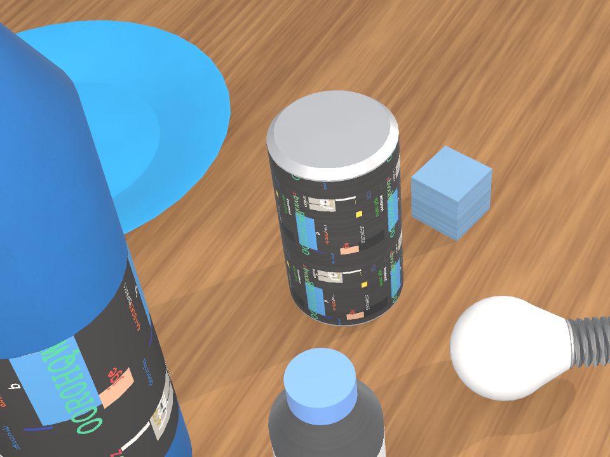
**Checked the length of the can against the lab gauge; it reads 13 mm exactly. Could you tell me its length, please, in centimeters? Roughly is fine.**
I think there's been a mix-up: it looks like 13 centimeters, not 13 mm.

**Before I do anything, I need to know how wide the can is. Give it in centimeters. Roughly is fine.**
approximately 6 centimeters

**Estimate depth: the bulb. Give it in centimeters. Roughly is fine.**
approximately 50 centimeters

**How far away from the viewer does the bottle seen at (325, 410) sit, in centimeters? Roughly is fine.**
approximately 42 centimeters

